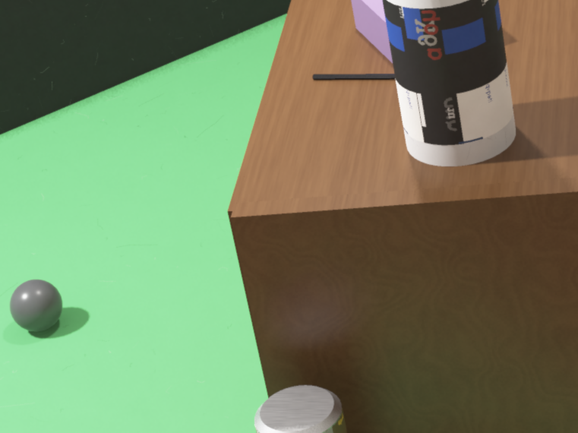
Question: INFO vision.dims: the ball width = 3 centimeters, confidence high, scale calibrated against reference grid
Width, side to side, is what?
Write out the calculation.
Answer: Actual size = 3.0 cm (your figure)
There's nothing to calculate: the width is 3.0 cm.
